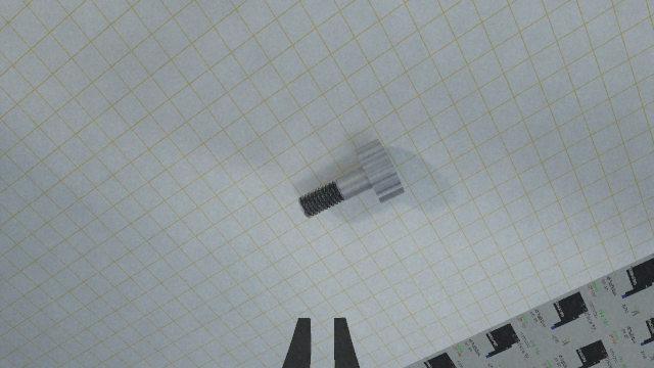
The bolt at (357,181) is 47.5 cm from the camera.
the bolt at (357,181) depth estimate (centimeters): 47.5
